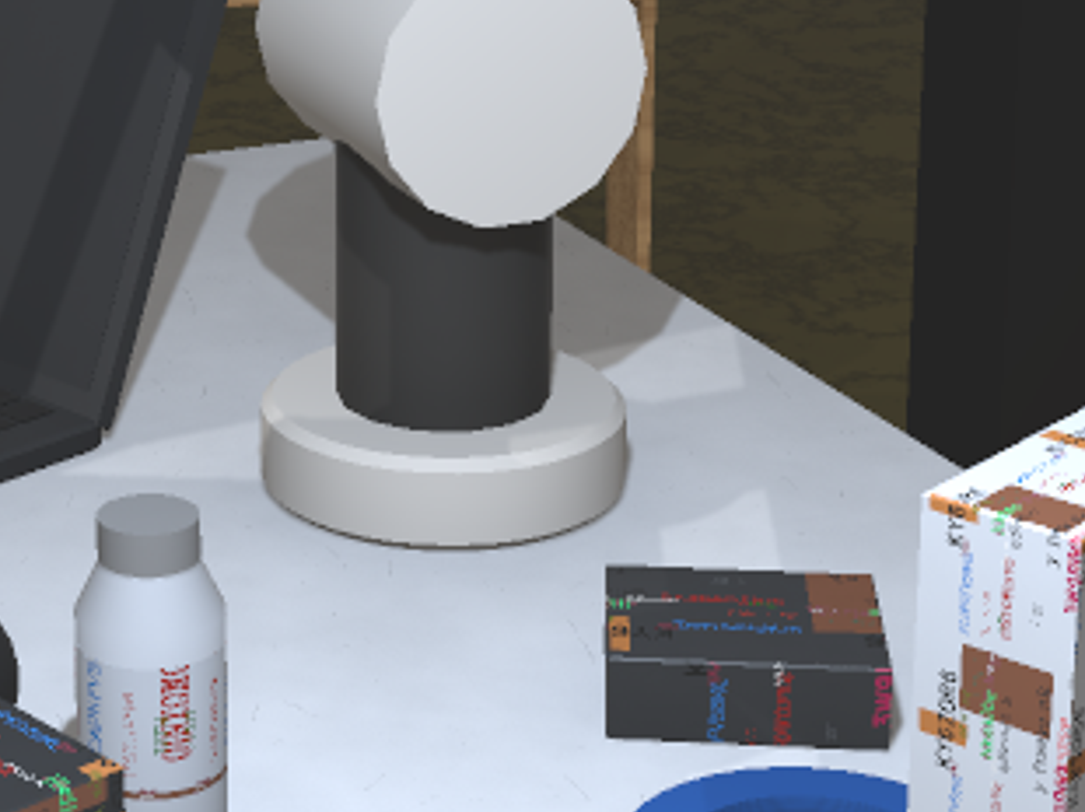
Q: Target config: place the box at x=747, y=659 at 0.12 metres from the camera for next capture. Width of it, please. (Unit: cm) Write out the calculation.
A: Depth ≈ 98.8 cm
Edges: (607, 652), (890, 663)
Span in the image = sqrt((890 - 607)^2 + (663 - 652)^2) = 283 px
Focal length ≈ 3240 px
Actual span = depth * span in the image / focal length = 98.8 * 283 / 3240 = 8.6 cm
